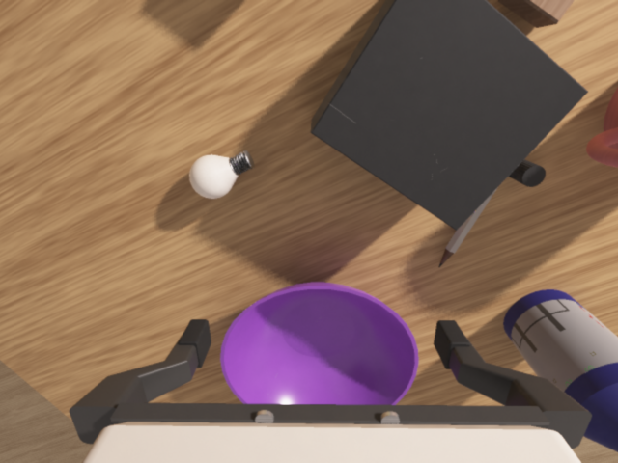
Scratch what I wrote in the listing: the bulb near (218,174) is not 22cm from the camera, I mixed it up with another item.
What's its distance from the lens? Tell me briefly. Maybe 23.3cm.
